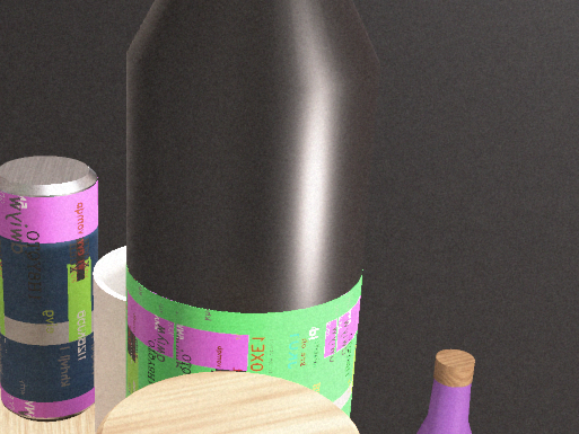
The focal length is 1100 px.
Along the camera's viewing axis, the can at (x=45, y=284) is 55.2 cm out.
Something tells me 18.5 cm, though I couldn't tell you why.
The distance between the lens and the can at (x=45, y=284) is 55.2 cm.
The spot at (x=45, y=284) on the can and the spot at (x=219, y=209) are 22.1 cm apart.
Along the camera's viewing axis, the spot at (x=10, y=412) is 59.2 cm out.
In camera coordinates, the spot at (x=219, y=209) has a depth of 35.8 cm.
